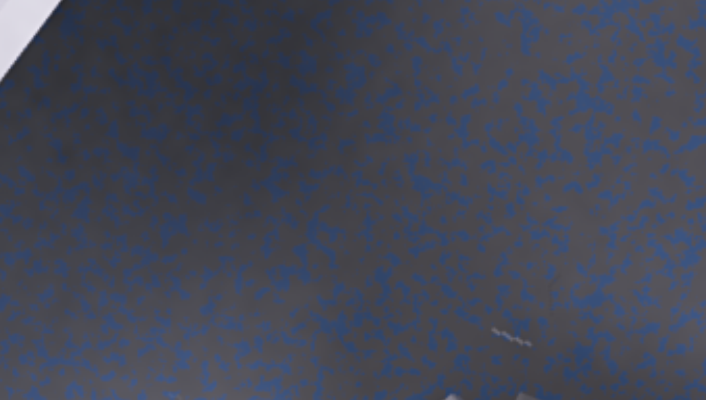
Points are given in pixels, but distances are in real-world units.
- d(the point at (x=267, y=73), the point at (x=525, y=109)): 3cm.
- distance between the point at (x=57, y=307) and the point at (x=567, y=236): 7cm.
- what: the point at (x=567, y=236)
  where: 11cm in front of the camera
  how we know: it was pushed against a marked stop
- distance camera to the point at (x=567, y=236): 11cm.
